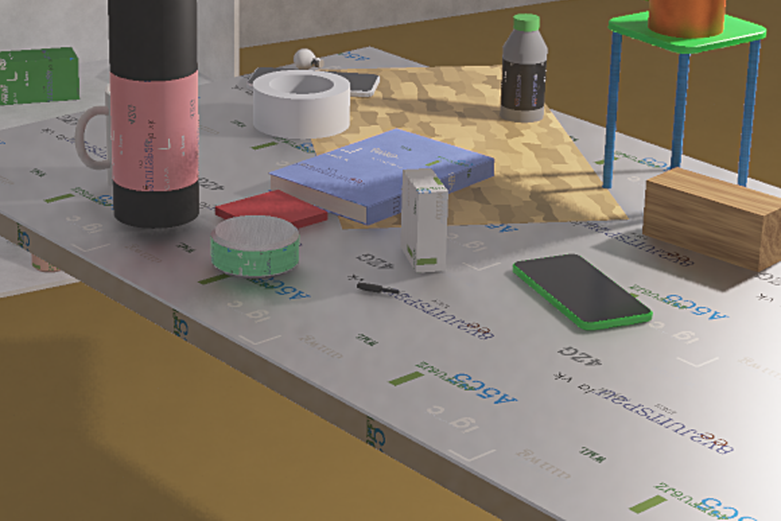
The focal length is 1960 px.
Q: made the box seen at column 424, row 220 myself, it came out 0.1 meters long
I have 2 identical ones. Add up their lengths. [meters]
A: 0.2 meters.
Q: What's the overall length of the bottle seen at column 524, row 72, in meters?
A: Roughly 0.12 meters.
